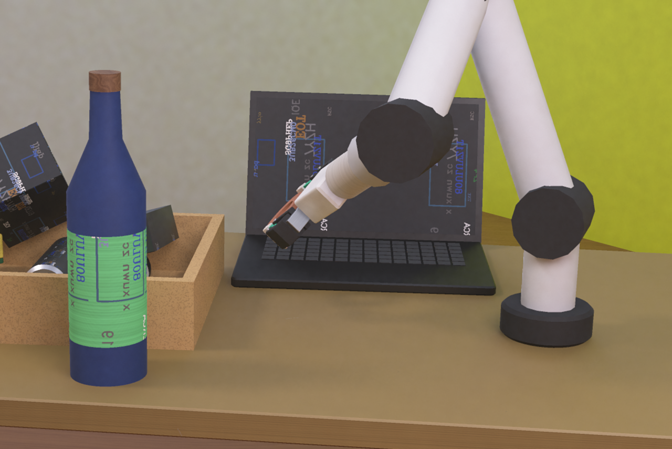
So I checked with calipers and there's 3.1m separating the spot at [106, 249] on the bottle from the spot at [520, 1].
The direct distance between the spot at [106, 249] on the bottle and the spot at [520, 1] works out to 3.1m.
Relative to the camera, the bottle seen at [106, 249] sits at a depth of 1m.
